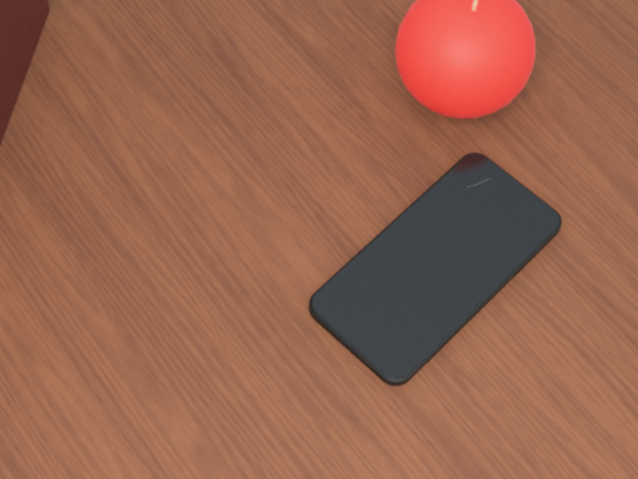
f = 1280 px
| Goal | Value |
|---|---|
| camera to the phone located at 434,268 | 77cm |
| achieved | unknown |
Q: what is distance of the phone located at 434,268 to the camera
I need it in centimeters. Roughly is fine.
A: ~70cm
